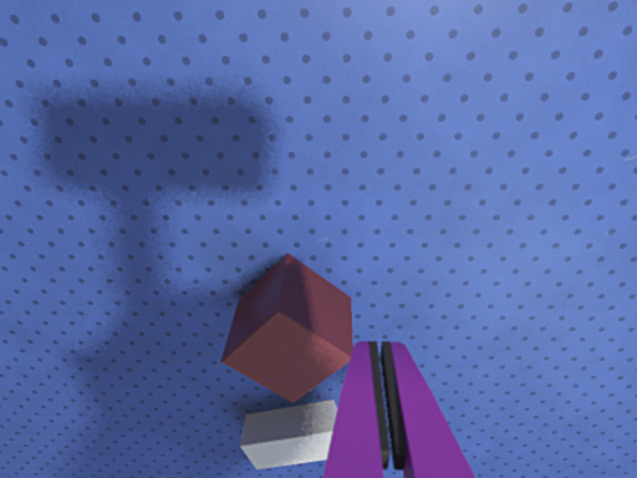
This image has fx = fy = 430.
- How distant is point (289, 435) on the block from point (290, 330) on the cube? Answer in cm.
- approx. 10.6 cm
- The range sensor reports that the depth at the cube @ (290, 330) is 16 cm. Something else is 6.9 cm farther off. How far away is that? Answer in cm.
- 22.9 cm
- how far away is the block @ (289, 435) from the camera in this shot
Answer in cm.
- approx. 22.9 cm
